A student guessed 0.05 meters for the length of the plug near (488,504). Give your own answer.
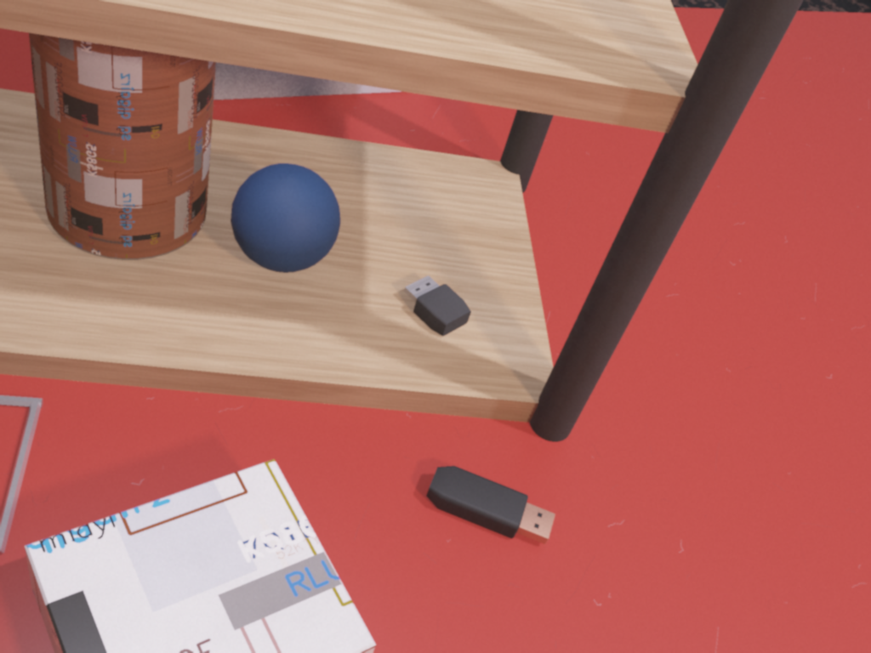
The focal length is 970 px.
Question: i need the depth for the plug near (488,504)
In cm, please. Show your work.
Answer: Actual span ≈ 4.8 cm
Edges: (431, 481), (550, 529)
Span in pixels = √((550 − 431)² + (529 − 481)²) = 128 px
Depth = focal length × actual span ÷ span in pixels = 970 × 4.8 ÷ 128 = 36.4 cm
